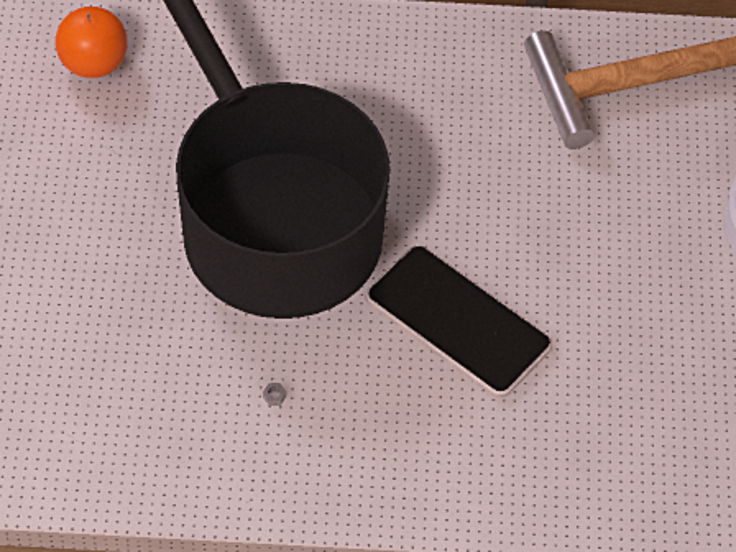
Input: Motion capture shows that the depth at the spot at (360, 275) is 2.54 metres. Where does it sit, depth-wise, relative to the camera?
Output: The scene depth at the spot at (360, 275) is 2.54 metres.
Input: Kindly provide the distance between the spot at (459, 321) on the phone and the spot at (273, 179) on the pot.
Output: The direct distance between the spot at (459, 321) on the phone and the spot at (273, 179) on the pot works out to 0.25 metres.
